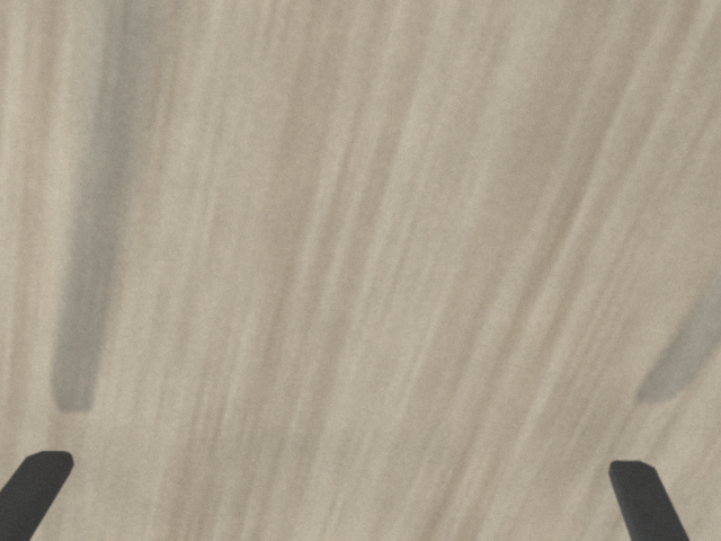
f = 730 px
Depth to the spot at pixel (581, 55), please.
Maybe 9.1 cm.
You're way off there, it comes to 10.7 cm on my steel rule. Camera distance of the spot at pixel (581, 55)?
Depth: 10.7 cm.
